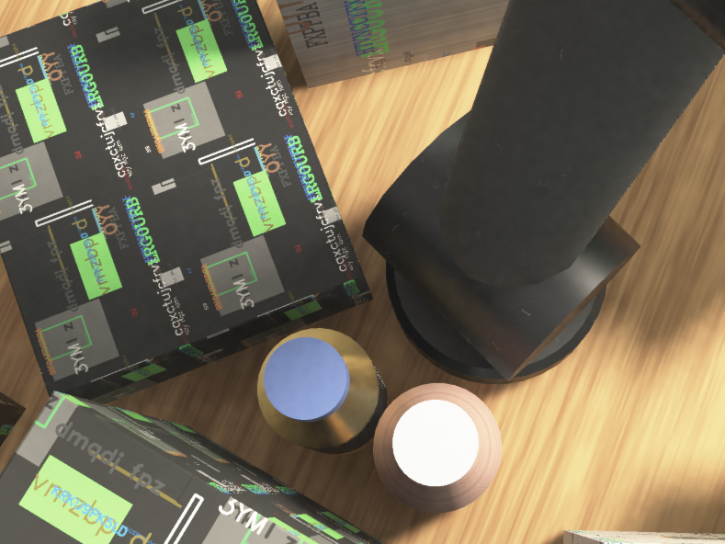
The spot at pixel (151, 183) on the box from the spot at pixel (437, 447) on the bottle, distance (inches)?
7 in

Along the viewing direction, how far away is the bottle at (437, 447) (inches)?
18 in

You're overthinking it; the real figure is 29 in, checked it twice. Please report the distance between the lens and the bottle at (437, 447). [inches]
29 in

